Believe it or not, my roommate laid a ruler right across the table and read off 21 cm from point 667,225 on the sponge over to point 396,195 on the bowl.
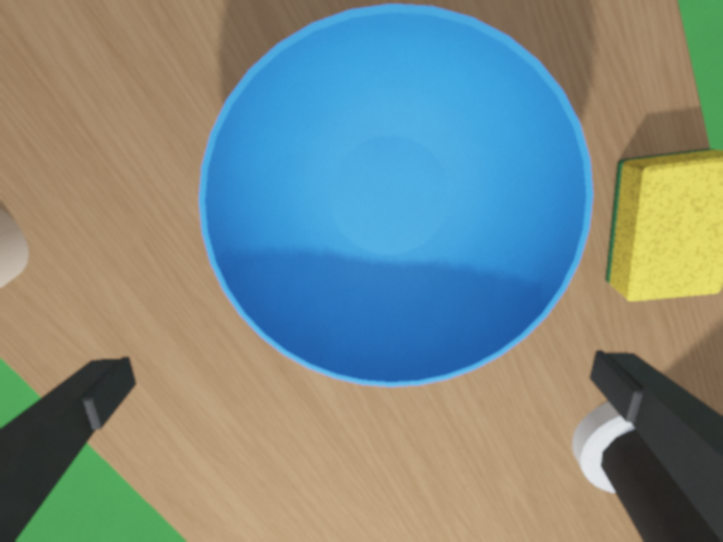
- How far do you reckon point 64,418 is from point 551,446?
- 49 cm.
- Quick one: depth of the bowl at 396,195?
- 35 cm.
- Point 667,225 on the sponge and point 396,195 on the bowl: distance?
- 21 cm.
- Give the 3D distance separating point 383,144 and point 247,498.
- 46 cm.
